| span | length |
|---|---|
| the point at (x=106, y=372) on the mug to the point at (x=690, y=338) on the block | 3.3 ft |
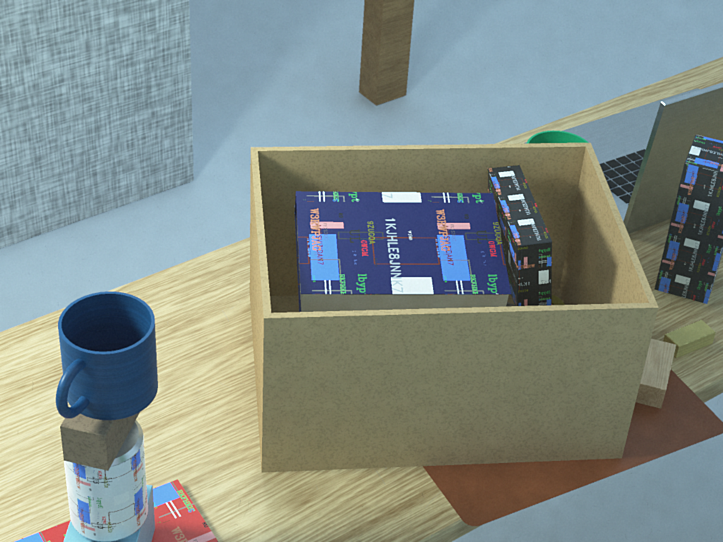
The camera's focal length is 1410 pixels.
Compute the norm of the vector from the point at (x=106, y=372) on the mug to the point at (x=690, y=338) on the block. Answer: The vector from the point at (x=106, y=372) on the mug to the point at (x=690, y=338) on the block has a length of 3.3 ft.
